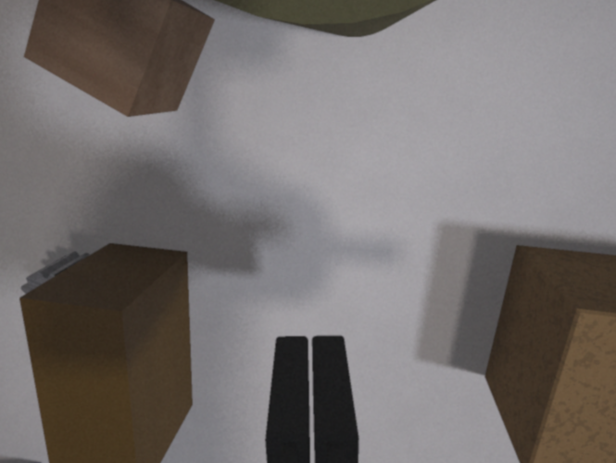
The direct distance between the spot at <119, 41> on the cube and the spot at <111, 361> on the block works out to 10.4 cm.
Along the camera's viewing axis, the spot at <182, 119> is 16.8 cm out.
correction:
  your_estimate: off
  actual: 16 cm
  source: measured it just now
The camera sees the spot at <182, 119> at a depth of 16 cm.
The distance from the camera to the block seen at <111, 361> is 13.7 cm.
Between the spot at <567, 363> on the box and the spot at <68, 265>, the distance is 18 cm.
